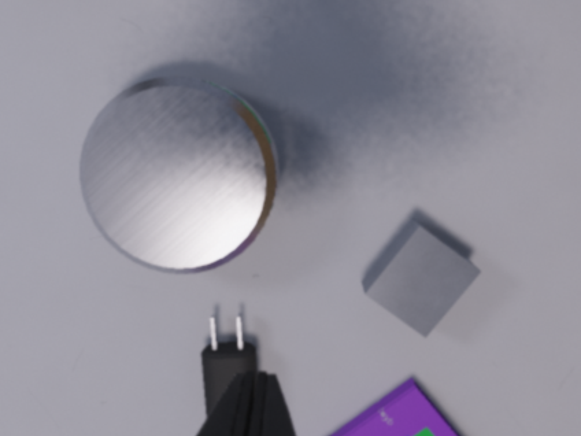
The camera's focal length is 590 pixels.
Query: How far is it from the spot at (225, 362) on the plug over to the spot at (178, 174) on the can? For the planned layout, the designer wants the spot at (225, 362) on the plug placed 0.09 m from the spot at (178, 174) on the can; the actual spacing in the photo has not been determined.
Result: 0.095 m
